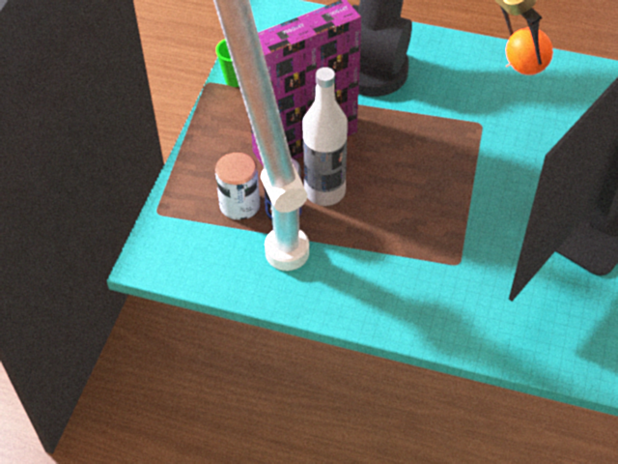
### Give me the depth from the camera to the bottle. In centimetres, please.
Around 180 cm

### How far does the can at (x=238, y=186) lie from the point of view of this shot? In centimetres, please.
Around 184 cm

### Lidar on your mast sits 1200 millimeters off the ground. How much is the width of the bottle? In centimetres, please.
Around 7 cm

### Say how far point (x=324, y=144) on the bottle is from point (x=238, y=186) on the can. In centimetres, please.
Around 17 cm

